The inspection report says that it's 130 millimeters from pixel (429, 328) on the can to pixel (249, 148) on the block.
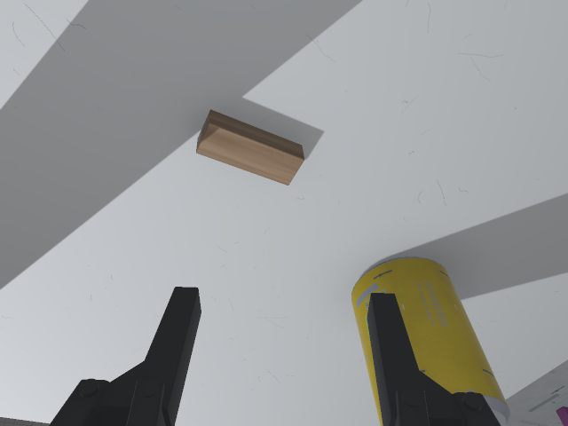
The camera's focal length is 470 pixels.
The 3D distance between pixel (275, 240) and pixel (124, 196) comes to 85 millimeters.
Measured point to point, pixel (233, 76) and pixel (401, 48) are 72 millimeters apart.
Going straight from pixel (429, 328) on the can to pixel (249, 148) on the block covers 130 millimeters.
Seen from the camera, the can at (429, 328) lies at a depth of 241 millimeters.
